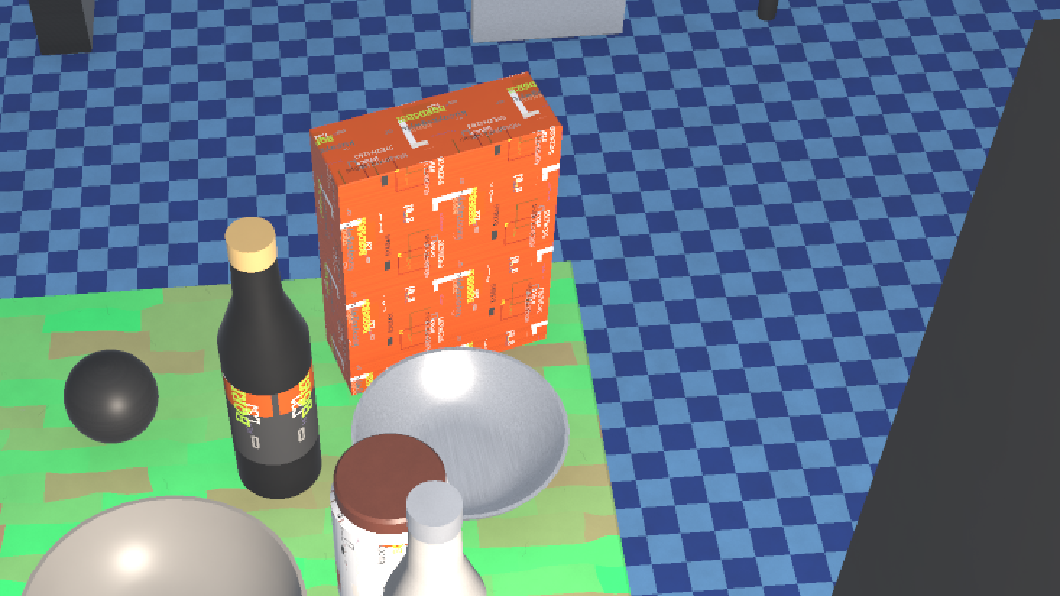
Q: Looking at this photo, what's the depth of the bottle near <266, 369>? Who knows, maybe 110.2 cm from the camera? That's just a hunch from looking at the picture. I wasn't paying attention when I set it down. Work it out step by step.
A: Real size ≈ 5.8 cm
Edge pixels: (220, 364), (310, 351)
Size in the image = √((310 − 220)² + (364 − 351)²) = 91 px
Focal length ≈ 1680 px
Depth = focal length × real size ÷ size in the image = 1680 × 5.8 ÷ 91 = 107.1 cm
